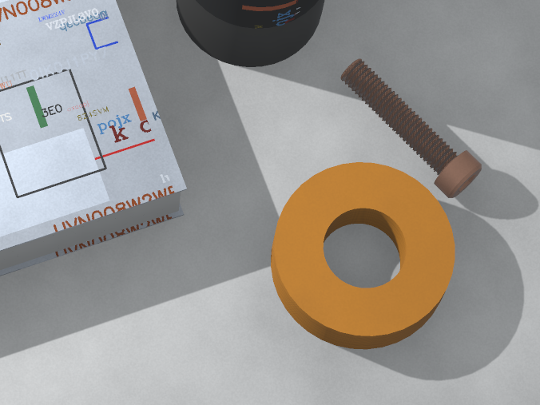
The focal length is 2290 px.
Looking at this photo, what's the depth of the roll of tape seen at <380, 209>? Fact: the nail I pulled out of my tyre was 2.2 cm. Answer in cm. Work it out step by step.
Actual size ≈ 6.9 cm
Edge pixels: (277, 222), (446, 288)
Size in the image = √((446 − 277)² + (288 − 222)²) = 181 px
Distance from the camera = focal length × actual size ÷ size in the image = 2290 × 6.9 ÷ 181 = 87.3 cm
